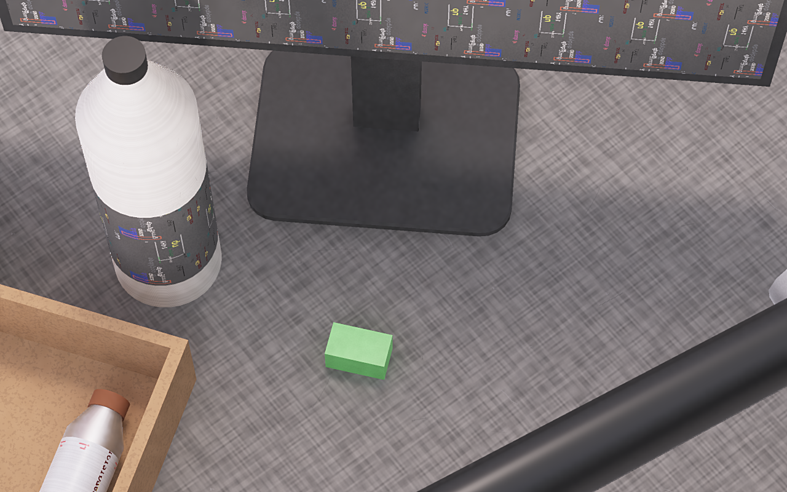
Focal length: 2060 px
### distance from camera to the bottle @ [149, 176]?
1.48 metres

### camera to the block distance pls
1.62 metres

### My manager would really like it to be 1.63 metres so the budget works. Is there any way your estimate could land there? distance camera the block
1.62 metres

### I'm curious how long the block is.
0.05 metres

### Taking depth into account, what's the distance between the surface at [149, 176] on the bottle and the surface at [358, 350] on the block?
0.25 metres

